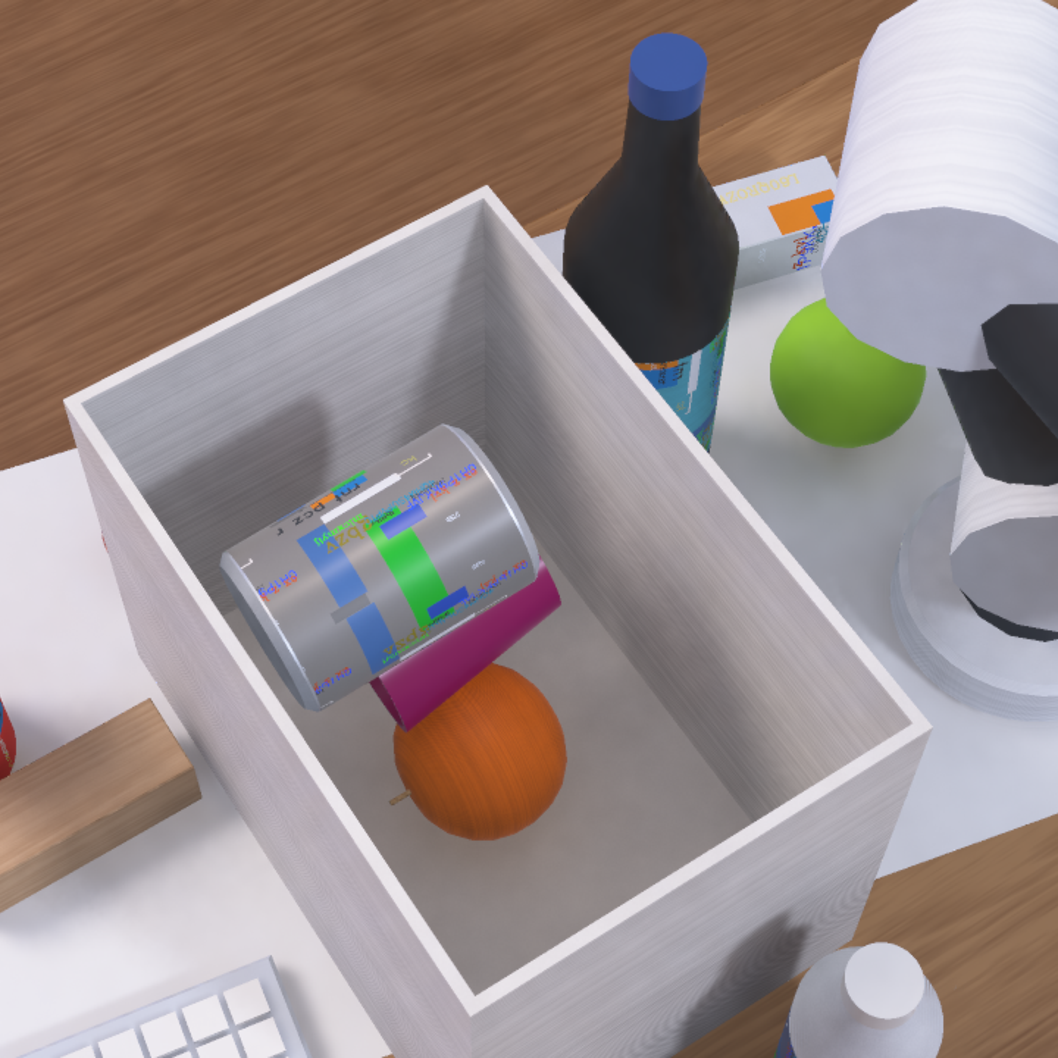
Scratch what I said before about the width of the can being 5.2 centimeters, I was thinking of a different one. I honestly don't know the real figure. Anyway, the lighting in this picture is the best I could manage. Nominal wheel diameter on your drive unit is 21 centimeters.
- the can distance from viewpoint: 87.5 centimeters
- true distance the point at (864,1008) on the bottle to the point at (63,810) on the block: 37.1 centimeters
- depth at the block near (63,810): 101.1 centimeters
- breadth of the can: 7.2 centimeters
